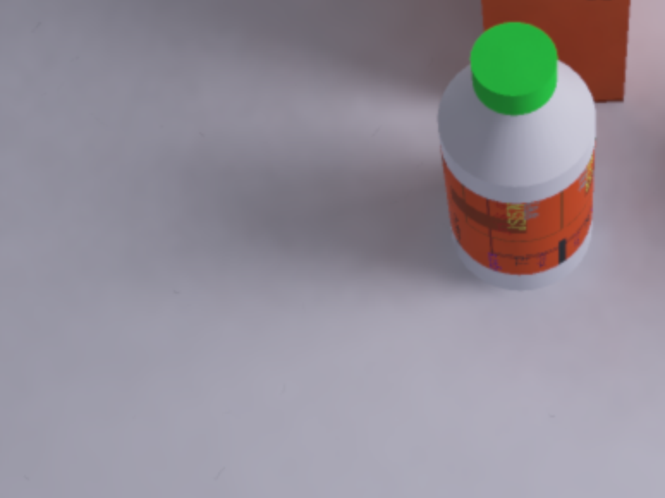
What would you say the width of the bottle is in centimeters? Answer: The true width of the bottle is 5.5 centimeters.
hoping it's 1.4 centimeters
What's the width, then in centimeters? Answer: The true width of the bottle is 5.5 centimeters.
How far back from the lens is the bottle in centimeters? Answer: The depth of the bottle is 57.4 centimeters.
